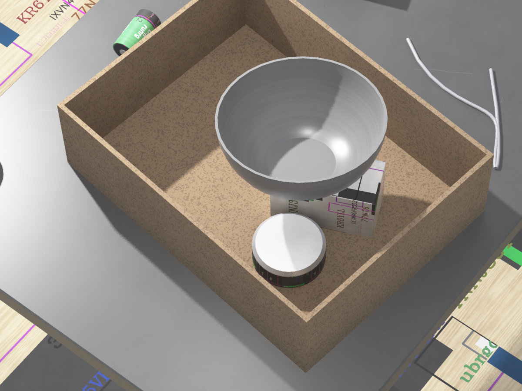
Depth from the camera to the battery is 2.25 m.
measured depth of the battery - 2.25 m
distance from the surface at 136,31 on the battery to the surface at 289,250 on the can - 0.36 m
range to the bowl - 2.11 m
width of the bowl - 0.19 m
